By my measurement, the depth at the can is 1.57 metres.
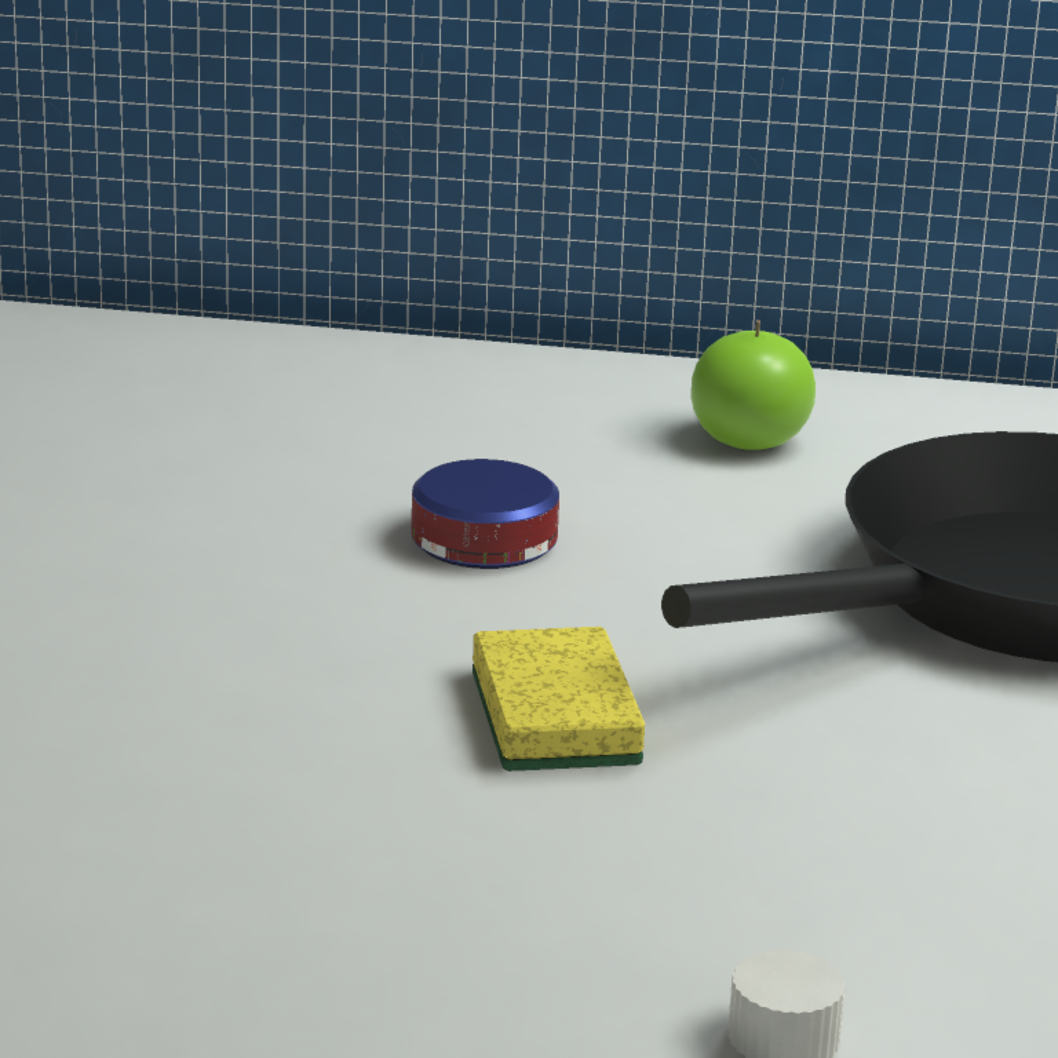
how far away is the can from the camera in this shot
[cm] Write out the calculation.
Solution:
Depth = 157.0 cm (as stated)
No estimate is needed, so the answer is 157.0 cm.
